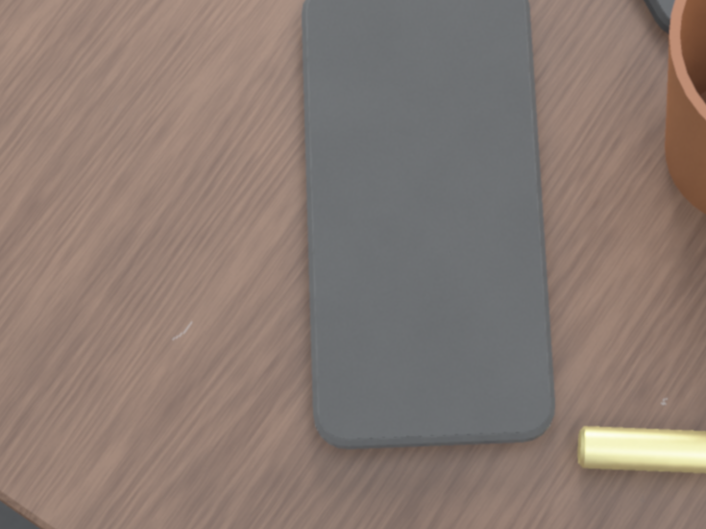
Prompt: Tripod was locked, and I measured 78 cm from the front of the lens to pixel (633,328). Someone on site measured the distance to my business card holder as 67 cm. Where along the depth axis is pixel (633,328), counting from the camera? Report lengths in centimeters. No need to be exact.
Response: 78 cm

